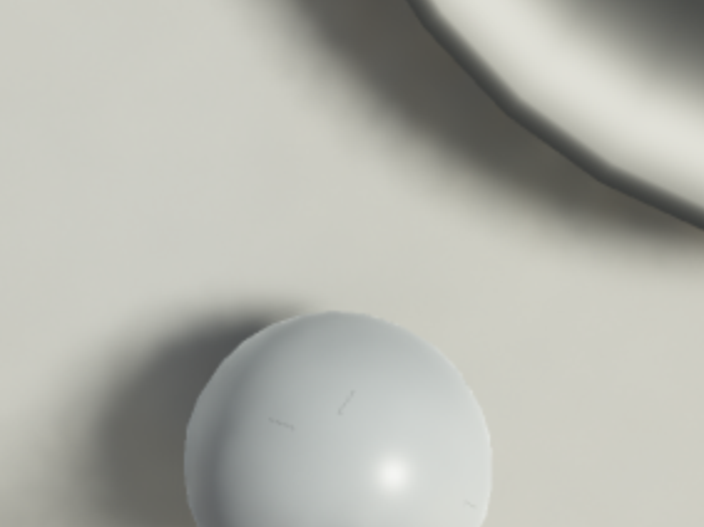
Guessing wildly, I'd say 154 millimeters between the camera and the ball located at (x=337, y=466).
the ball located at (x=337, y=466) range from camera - 156 millimeters
